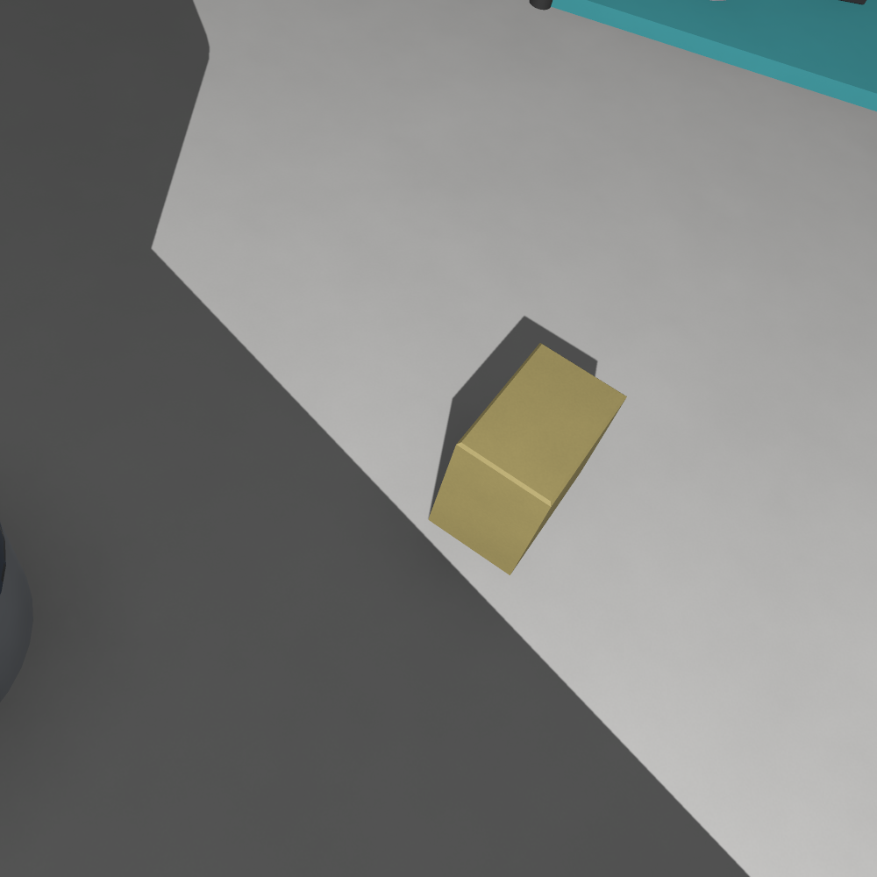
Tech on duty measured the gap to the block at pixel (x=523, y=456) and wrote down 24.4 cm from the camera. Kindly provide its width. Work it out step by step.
Depth ~ 24.4 cm, as given
Edges: (474, 422), (570, 487)
Span in the image = sqrt((570 - 474)**2 + (487 - 422)**2) = 116 px
Focal length ~ 880 px
Real span = depth * span in the image / focal length = 24.4 * 116 / 880 = 3.2 cm
